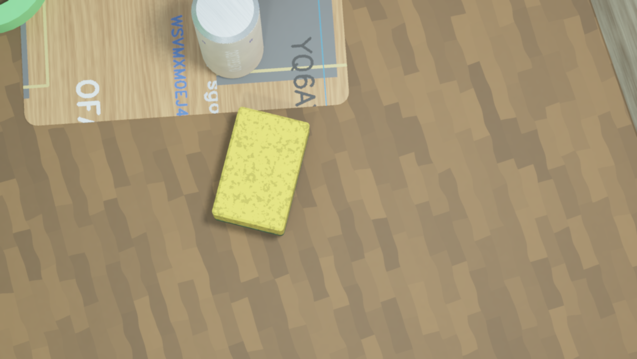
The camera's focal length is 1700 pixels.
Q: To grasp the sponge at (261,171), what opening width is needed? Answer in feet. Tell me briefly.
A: The sponge at (261,171) measures 0.2 ft across.
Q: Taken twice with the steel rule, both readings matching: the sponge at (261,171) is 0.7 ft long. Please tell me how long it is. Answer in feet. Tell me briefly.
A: The longest visible dimension of the sponge at (261,171) is 0.7 ft.
